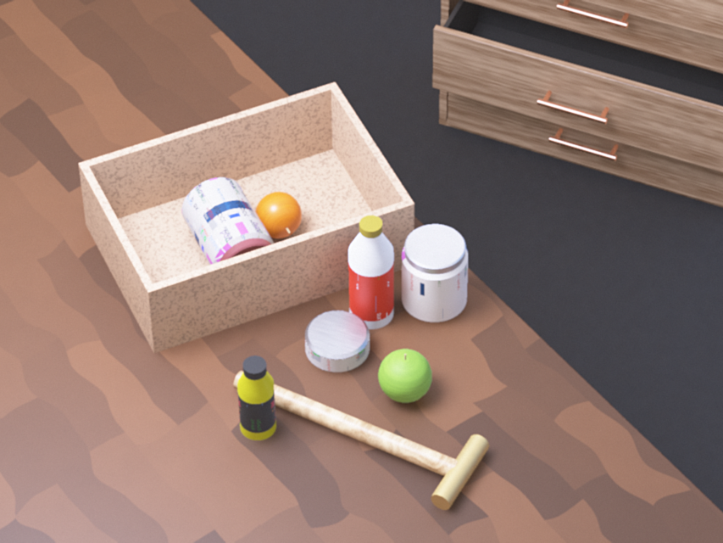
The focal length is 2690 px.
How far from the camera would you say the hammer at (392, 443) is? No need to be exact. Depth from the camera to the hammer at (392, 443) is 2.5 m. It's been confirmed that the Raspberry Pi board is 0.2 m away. 2.5 m
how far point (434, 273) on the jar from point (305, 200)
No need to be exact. 0.2 m
